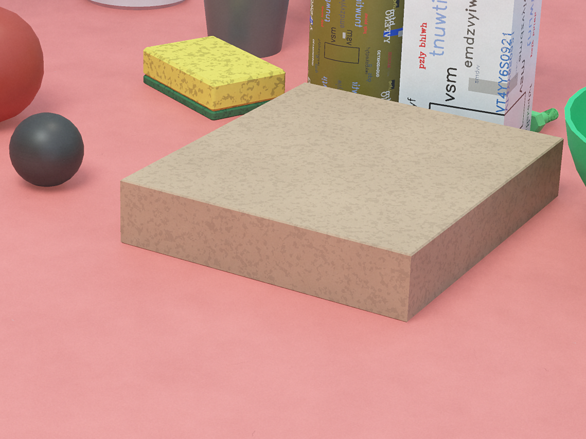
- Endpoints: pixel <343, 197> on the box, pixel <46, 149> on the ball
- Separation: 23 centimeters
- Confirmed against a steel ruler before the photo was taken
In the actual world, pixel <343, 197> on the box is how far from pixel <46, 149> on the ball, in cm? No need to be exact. 23 centimeters
